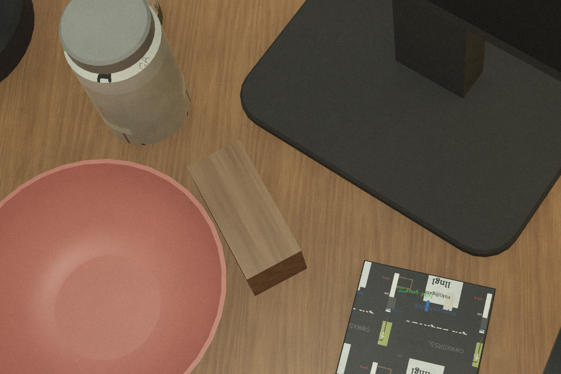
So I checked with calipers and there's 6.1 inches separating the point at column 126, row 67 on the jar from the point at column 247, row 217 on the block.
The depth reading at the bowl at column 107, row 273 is 38.3 inches.
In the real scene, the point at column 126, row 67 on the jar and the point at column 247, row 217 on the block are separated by 6.1 inches, point to point.
